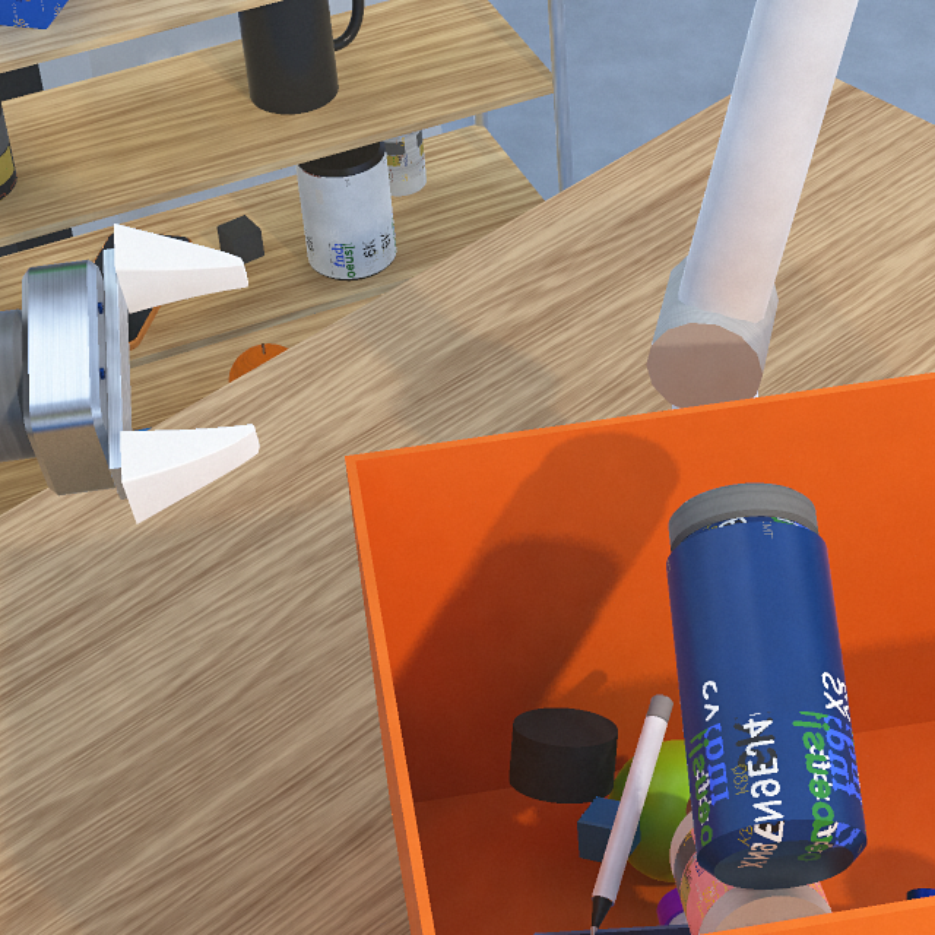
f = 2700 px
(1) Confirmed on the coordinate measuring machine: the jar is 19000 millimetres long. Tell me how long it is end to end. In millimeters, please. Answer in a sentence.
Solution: I think there's been a mix-up: it looks like 160 millimetres, not 19000 millimetres.
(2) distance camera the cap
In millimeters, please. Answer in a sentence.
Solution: It's 1218 millimetres away.
